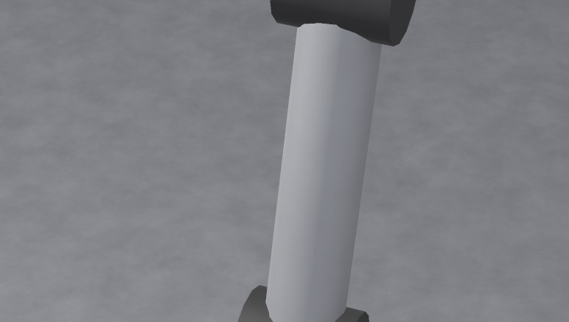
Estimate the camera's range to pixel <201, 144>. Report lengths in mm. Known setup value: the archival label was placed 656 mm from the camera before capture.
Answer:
2455
